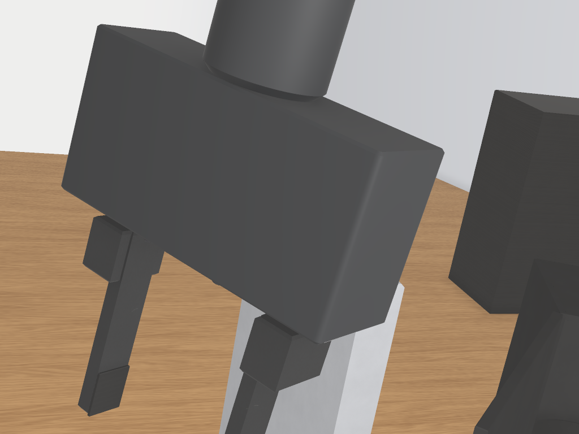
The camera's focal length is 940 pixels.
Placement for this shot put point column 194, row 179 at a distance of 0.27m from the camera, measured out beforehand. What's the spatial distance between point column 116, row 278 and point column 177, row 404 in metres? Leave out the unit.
1.885

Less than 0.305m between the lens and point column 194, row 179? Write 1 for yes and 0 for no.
1

